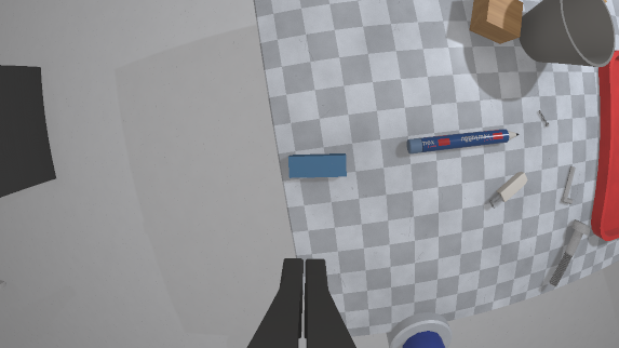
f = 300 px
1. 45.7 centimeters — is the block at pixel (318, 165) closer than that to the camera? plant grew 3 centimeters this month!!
Yep.
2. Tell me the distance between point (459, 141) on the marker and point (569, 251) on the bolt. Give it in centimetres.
25.3 centimeters.
